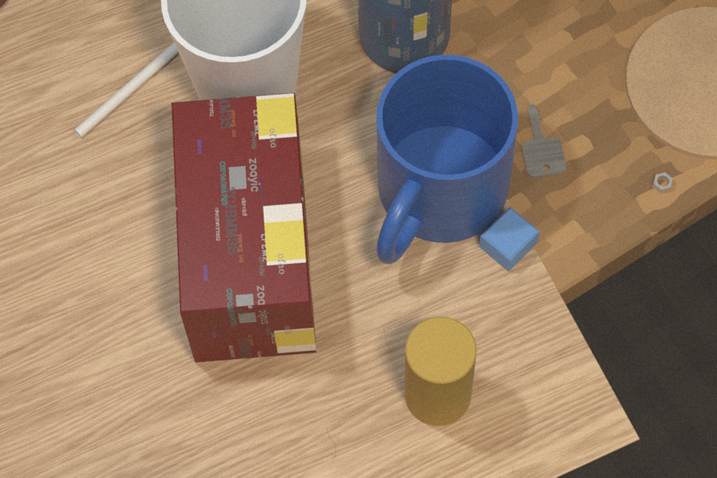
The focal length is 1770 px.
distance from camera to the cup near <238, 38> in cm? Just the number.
101
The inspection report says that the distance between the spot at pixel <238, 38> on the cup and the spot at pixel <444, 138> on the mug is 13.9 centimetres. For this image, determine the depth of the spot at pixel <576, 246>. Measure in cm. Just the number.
104.6
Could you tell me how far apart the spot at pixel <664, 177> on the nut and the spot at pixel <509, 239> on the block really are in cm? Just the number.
10.7
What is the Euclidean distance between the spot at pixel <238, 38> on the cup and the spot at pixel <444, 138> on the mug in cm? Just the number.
13.9
